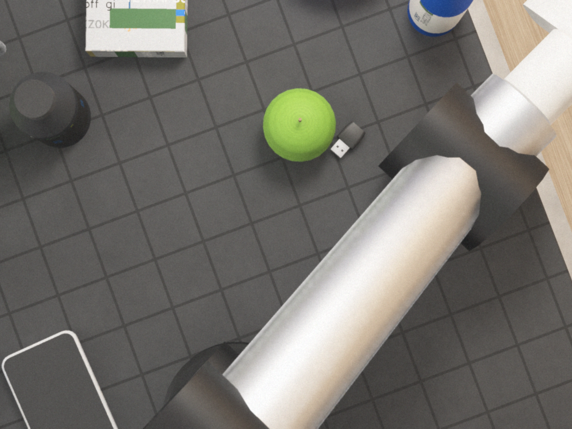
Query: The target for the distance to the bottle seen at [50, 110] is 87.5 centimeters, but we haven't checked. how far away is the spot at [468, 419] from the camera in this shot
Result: ~100.6 centimeters
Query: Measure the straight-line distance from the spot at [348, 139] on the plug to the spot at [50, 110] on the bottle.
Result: ~25.7 centimeters
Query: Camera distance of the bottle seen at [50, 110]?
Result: ~91.1 centimeters
